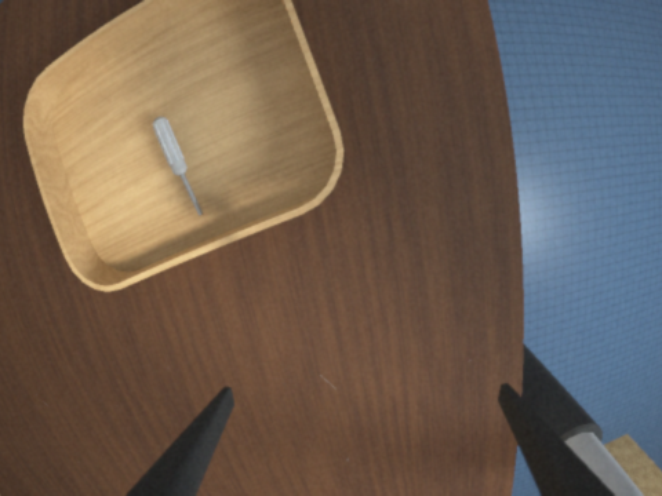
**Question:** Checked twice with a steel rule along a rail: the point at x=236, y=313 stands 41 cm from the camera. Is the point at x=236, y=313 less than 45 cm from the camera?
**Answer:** Yes.

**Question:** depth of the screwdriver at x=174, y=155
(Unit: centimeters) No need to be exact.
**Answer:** Approximately 35 cm.

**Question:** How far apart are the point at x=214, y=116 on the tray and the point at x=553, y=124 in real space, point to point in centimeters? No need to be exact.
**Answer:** Approximately 172 cm.

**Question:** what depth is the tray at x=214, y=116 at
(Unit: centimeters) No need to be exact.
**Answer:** Approximately 35 cm.

